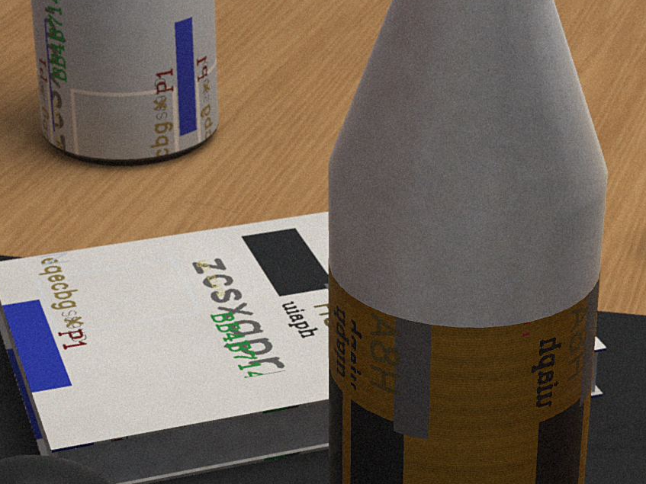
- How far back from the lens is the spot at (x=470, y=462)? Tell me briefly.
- About 0.372 metres.
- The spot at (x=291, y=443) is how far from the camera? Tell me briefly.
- Roughly 0.517 metres.
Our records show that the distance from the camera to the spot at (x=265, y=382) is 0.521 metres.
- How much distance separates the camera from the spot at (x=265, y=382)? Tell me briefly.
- Depth: 0.521 metres.
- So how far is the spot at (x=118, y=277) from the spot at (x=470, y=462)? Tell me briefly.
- Straight line: 0.233 metres.
